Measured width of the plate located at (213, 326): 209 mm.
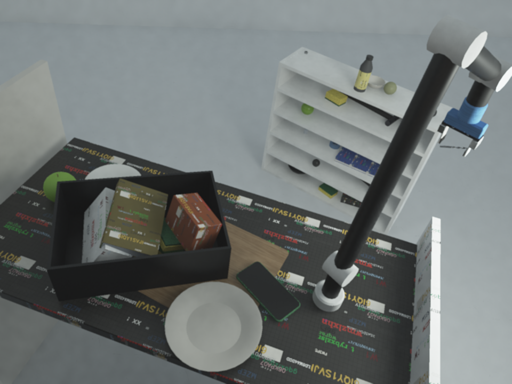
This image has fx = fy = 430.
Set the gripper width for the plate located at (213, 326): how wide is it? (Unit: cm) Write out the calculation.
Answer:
Real span ≈ 20.9 cm (as stated)
So the width is 20.9 cm.
